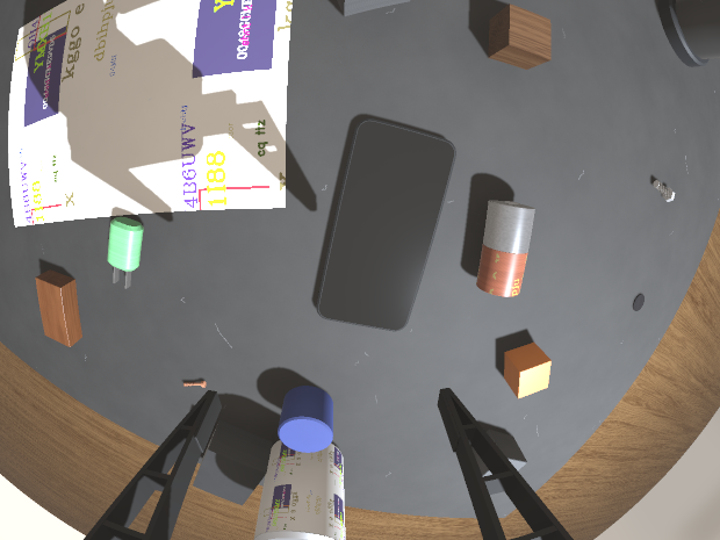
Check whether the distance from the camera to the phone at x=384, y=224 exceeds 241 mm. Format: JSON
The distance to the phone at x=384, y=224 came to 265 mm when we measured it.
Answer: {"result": true}
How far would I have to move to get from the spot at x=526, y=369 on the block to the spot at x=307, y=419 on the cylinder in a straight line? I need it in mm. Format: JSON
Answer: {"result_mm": 224}
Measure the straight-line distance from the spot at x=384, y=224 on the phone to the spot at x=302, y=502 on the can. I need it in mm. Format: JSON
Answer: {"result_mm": 274}
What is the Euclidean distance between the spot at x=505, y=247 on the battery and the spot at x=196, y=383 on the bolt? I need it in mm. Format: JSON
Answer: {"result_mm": 341}
